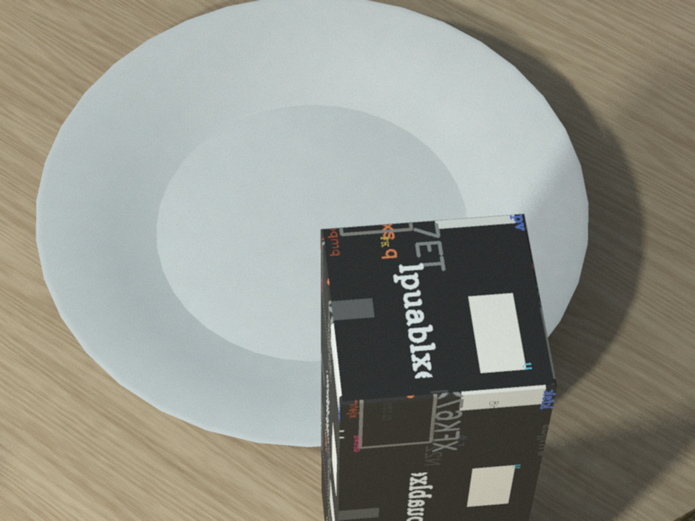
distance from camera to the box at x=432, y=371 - 23 in
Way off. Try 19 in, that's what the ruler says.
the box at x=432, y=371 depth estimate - 19 in
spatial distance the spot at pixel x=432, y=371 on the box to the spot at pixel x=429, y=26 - 11 in
